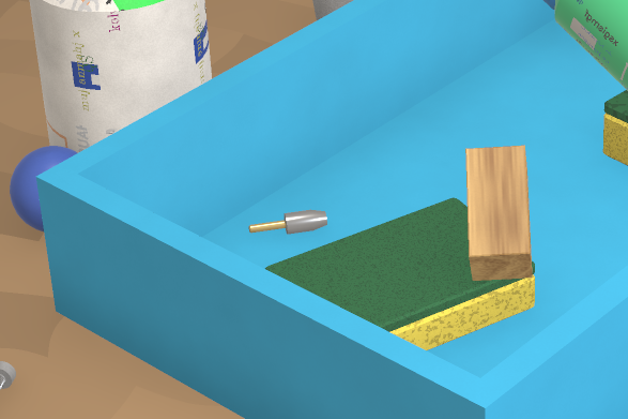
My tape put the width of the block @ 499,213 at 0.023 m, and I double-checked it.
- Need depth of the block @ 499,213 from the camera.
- roughly 0.786 m
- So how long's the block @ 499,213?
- roughly 0.051 m
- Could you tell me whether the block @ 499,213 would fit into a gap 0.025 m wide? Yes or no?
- yes
